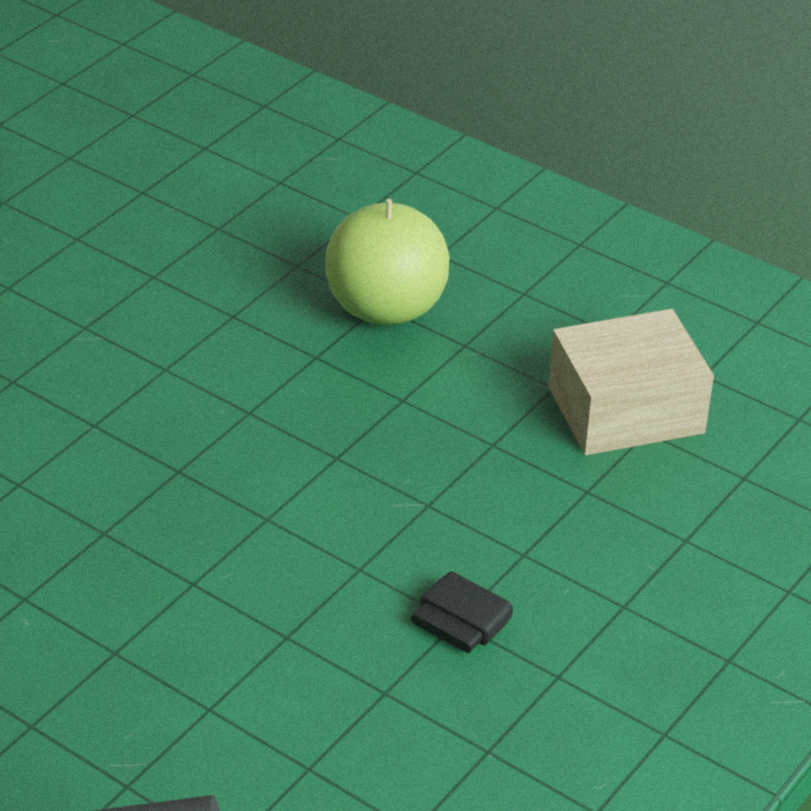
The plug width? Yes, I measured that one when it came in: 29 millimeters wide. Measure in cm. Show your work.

True size = 2.9 cm (as stated)
So the width is 2.9 cm.
